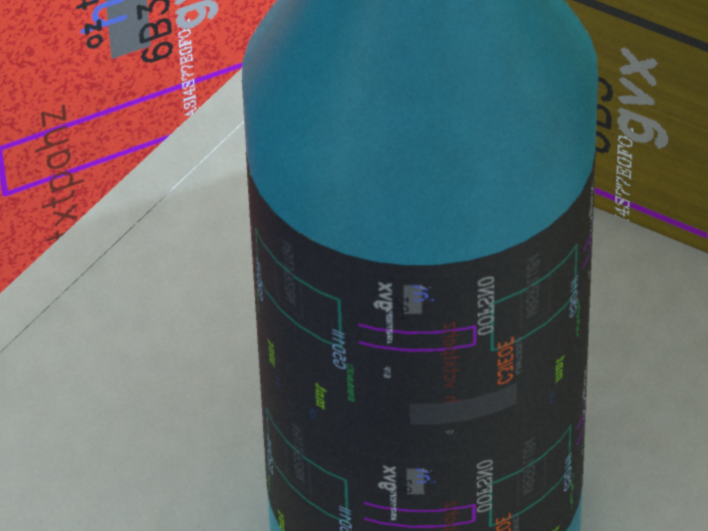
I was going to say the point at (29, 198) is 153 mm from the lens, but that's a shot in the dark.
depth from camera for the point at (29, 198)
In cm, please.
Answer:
142.1 centimetres.
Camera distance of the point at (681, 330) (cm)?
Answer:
78.6 centimetres.
